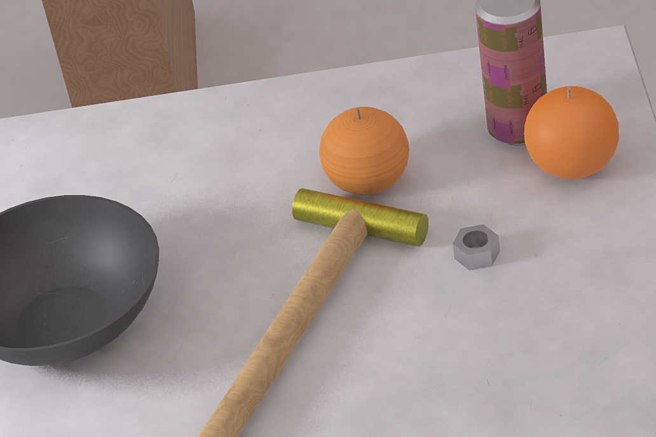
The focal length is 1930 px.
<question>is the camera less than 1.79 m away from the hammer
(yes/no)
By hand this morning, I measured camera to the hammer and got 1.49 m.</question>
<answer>Yes</answer>
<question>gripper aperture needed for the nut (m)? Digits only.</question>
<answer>0.04</answer>
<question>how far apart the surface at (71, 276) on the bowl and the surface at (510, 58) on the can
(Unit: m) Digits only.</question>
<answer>0.4</answer>
